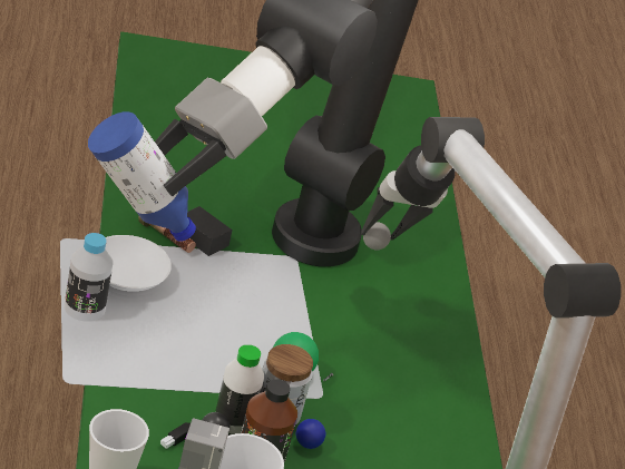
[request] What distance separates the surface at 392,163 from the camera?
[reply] 9.3 feet
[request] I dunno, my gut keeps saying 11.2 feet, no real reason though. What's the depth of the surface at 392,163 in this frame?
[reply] 9.3 feet
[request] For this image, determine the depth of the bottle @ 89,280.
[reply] 7.6 feet
